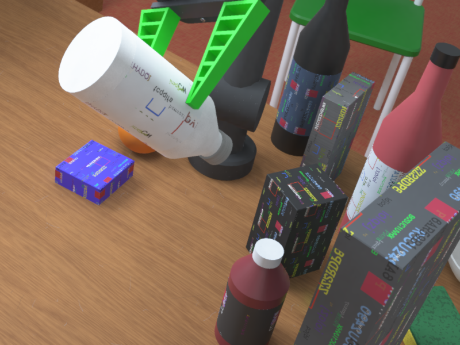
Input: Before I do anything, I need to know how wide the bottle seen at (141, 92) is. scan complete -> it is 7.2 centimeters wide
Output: 7.2 centimeters
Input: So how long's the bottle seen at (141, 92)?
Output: 19.3 centimeters
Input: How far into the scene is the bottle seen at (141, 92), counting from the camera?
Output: 56.8 centimeters
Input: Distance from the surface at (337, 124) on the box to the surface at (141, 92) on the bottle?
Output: 52.3 centimeters
